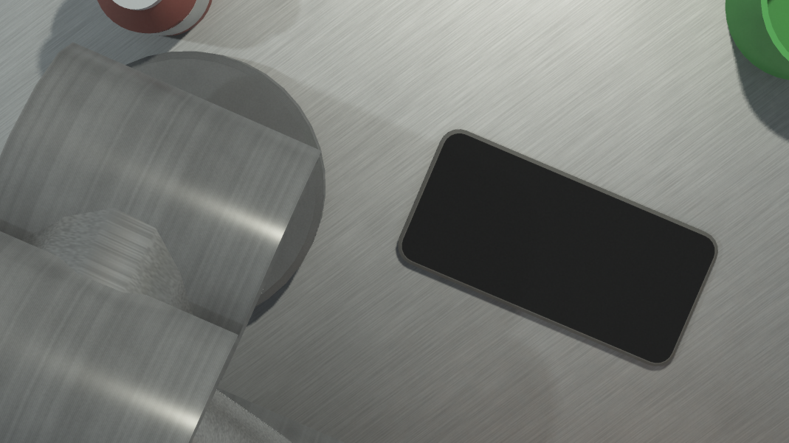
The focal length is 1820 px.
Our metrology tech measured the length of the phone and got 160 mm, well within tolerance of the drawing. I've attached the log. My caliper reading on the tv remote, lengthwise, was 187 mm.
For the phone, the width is 77 mm.
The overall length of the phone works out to 160 mm.
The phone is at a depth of 974 mm.
